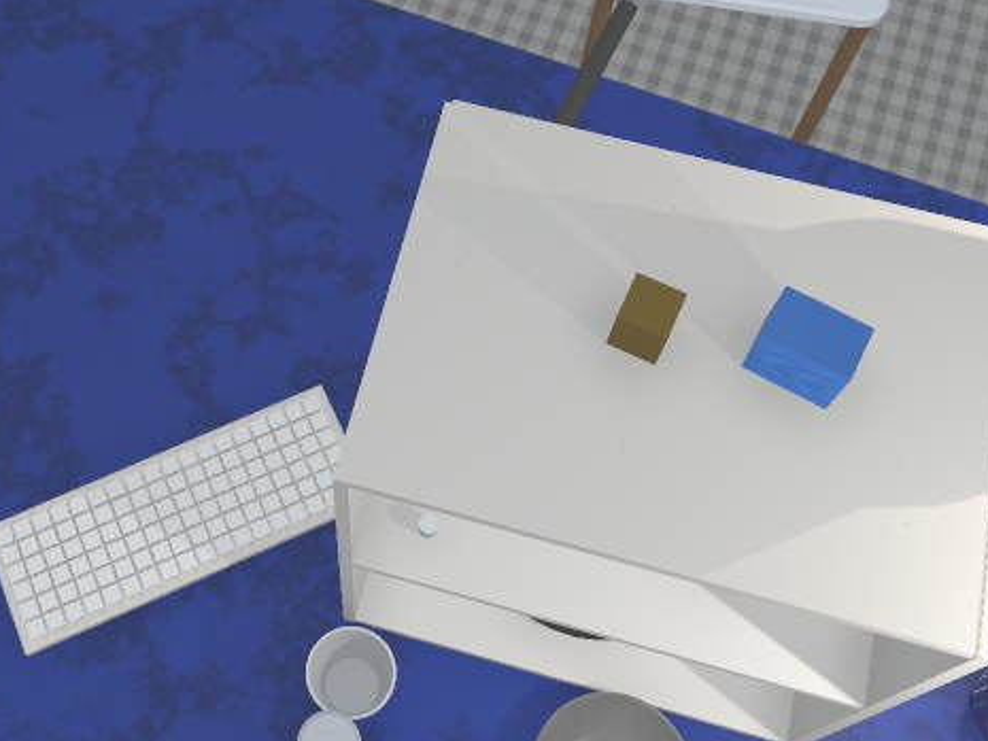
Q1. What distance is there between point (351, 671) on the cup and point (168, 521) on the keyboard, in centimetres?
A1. Around 22.5cm.

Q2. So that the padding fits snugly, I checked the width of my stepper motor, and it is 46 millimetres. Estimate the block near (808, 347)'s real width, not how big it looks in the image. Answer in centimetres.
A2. Around 6.3cm.

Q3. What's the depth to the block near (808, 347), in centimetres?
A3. Around 92.2cm.

